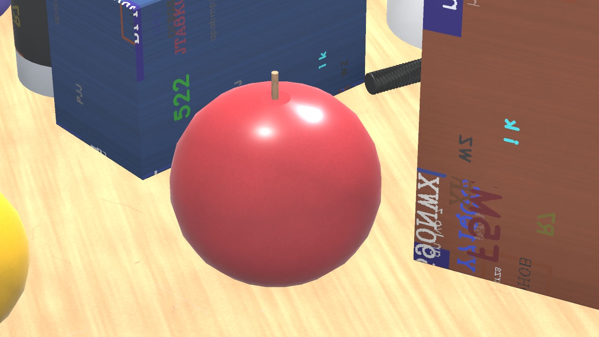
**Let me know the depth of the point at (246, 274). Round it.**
approx. 62cm

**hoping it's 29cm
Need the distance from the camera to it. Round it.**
approx. 62cm

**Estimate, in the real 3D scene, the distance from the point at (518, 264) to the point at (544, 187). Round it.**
approx. 4cm

